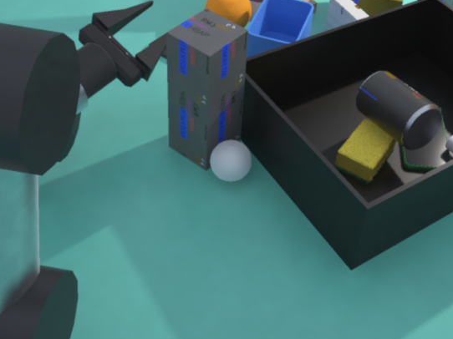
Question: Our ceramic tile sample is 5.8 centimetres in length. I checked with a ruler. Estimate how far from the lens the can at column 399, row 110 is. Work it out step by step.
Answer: True size ≈ 12.7 cm
Opposite edges: (362, 83), (434, 136)
Size in pixels = √((434 - 362)² + (136 - 83)²) = 89 px
Focal length ≈ 670 px
Depth = focal length × true size / size in pixels = 670 × 12.7 / 89 = 95.6 cm
